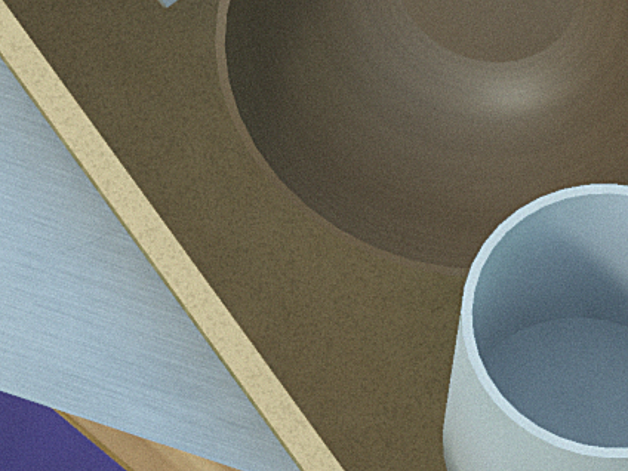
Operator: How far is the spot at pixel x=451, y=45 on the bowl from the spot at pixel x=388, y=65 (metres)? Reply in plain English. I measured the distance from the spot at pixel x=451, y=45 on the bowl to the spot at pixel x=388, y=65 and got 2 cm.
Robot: Straight line: 0.02 metres.
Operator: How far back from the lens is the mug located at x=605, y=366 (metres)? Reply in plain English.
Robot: The camera is 1.29 metres from the mug located at x=605, y=366.
